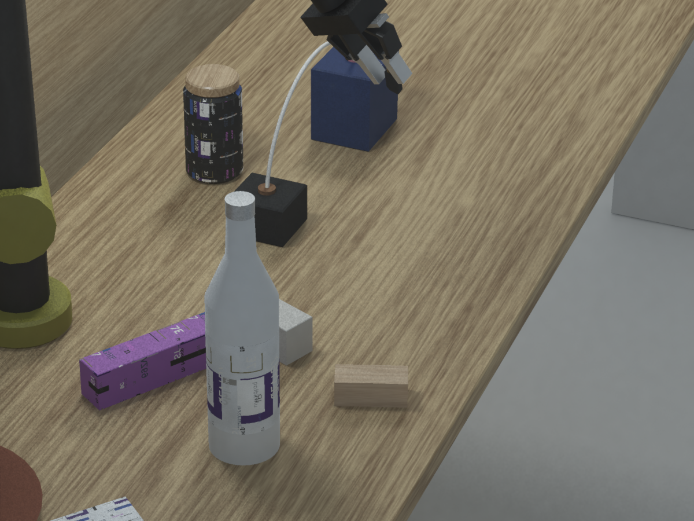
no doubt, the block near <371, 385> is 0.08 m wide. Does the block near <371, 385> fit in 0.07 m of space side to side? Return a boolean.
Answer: False
